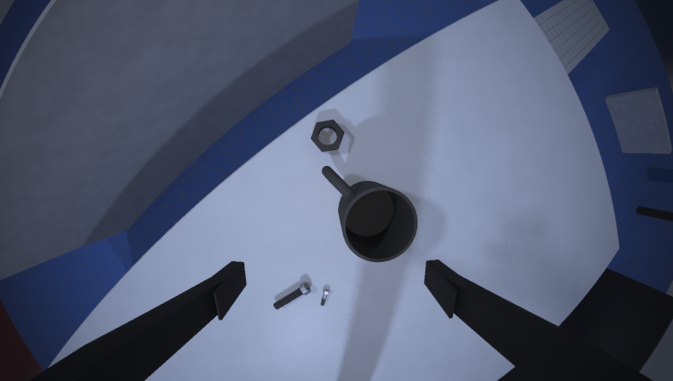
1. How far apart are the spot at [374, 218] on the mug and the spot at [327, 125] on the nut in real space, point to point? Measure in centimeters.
11.7
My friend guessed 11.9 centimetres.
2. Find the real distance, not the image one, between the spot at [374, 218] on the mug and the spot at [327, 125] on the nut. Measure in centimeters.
11.7
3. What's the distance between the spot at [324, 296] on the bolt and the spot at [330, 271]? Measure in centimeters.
3.2
